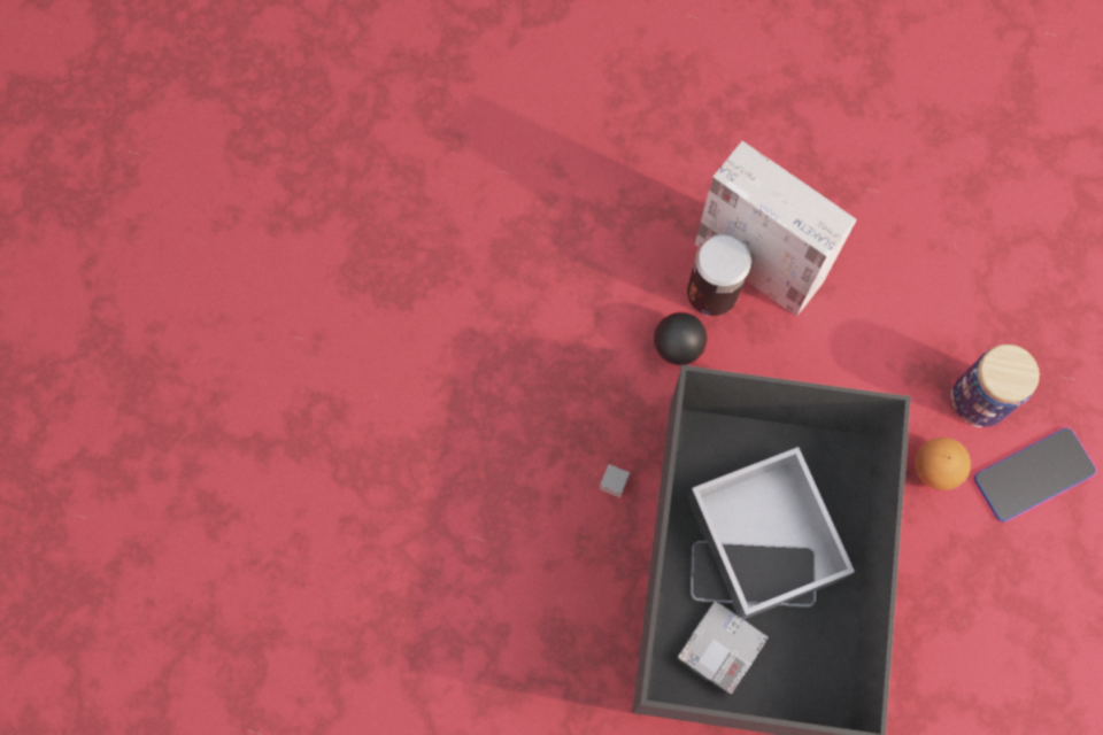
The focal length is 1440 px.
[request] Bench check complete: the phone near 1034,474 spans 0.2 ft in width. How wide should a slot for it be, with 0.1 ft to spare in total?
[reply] 0.3 ft
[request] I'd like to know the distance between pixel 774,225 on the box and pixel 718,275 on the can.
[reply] About 0.3 ft
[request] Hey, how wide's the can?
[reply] About 0.2 ft
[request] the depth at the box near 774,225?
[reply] About 4.9 ft
